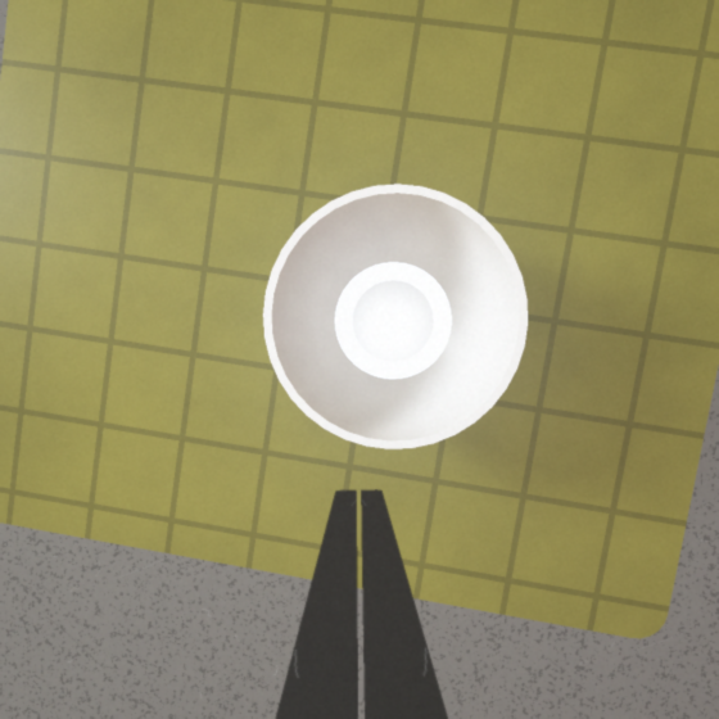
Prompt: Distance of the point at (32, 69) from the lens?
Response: Approximately 22.4 cm.

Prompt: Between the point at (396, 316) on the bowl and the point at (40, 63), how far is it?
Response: Approximately 20.1 cm.

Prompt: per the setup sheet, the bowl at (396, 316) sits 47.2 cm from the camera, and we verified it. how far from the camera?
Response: 47.2 cm.

